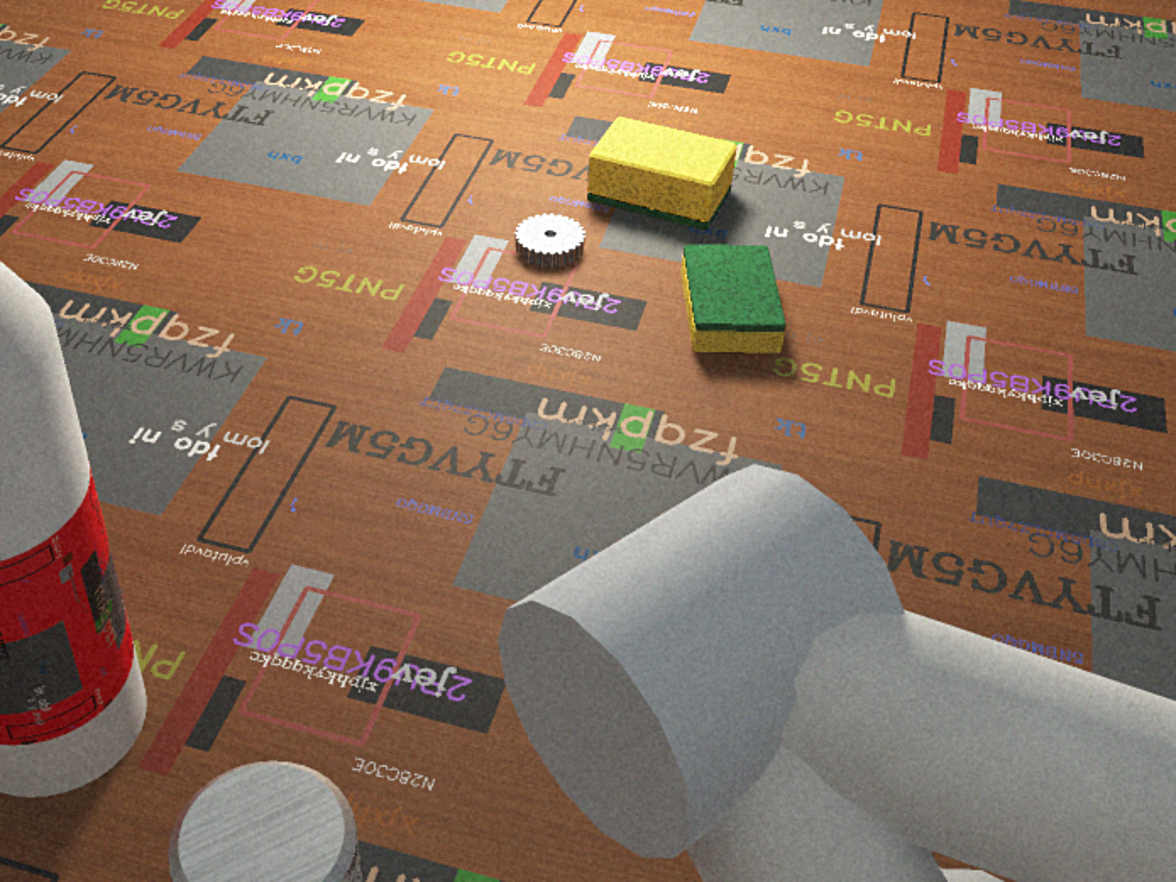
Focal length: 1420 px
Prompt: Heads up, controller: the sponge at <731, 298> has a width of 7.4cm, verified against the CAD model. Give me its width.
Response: 7.4cm

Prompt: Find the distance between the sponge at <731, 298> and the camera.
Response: About 112.4cm

